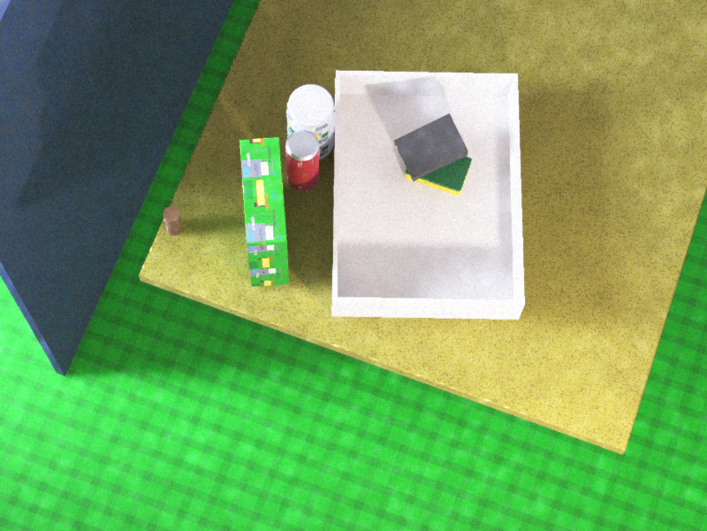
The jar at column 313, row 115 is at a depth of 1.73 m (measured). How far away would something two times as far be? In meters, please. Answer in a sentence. That would be 3.46 m.
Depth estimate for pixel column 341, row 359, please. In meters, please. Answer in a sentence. The depth of pixel column 341, row 359 is 2.42 m.
